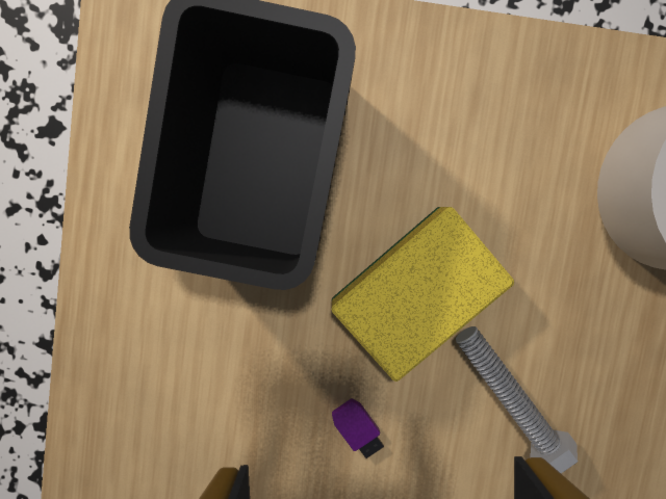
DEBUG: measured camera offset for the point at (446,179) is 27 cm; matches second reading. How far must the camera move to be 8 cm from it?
19 cm.

